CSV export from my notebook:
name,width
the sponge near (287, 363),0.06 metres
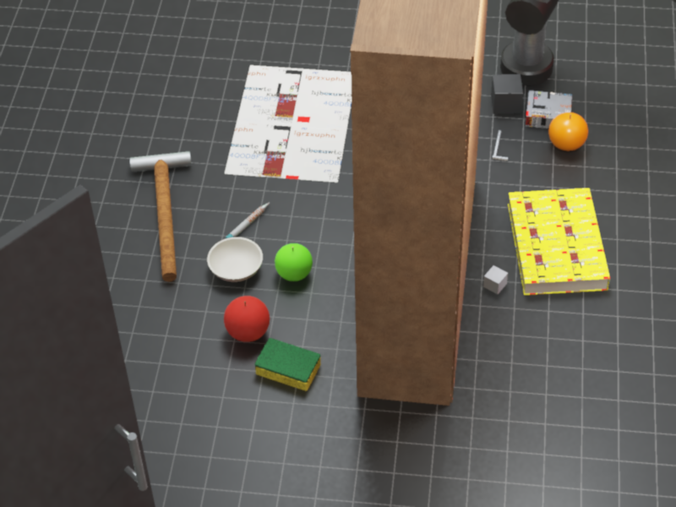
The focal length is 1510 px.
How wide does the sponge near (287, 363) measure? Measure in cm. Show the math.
Physical size = 6.0 cm (your figure)
There's nothing to calculate: the width is 6.0 cm.
